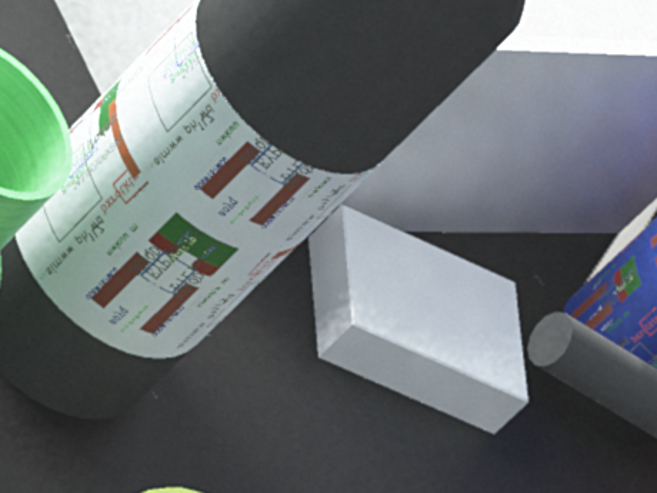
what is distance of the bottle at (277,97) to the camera 2.31 m
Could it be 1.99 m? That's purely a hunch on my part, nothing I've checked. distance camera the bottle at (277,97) 2.31 m
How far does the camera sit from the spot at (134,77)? 2.36 m
